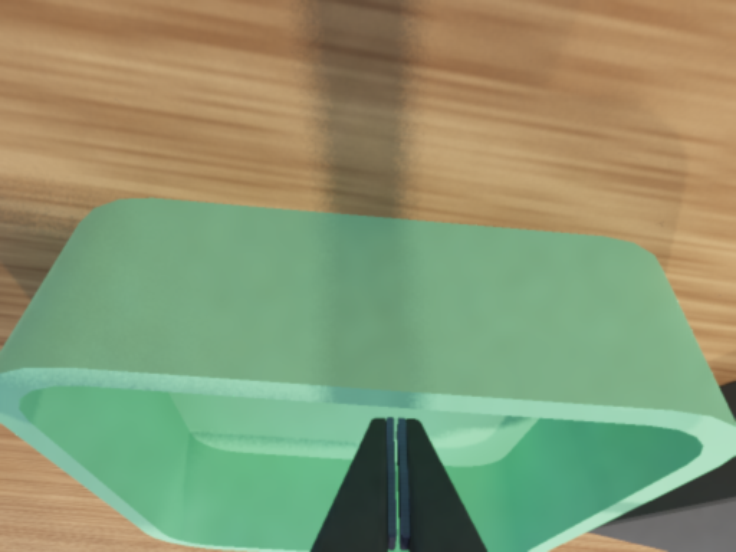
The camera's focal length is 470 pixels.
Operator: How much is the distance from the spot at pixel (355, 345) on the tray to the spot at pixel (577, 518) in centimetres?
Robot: Approximately 9.7 centimetres.
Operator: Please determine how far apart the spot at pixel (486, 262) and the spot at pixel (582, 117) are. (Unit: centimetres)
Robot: They're about 2.9 centimetres apart.
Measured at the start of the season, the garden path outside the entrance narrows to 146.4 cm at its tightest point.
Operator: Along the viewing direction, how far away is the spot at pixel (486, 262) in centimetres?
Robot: 8.8 centimetres or so.
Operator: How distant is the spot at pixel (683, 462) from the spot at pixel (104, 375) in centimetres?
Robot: Roughly 10.4 centimetres in a straight line.
